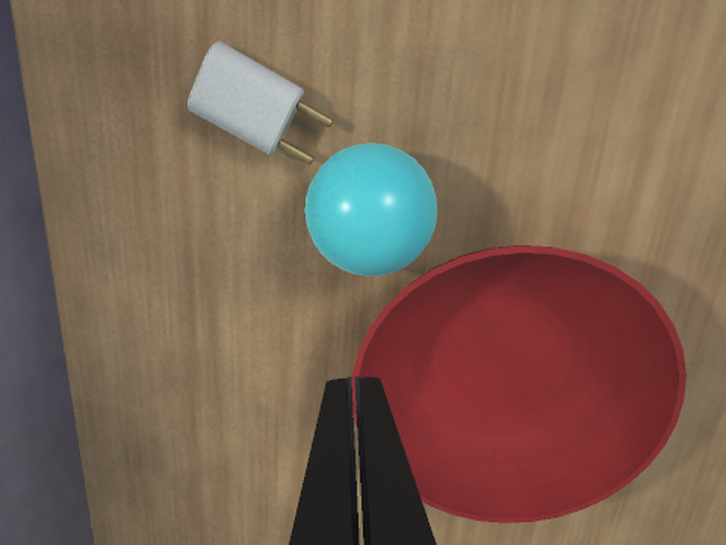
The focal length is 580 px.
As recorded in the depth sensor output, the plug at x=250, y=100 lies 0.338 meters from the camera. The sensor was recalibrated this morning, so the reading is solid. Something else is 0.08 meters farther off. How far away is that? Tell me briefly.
That comes to 0.418 meters.

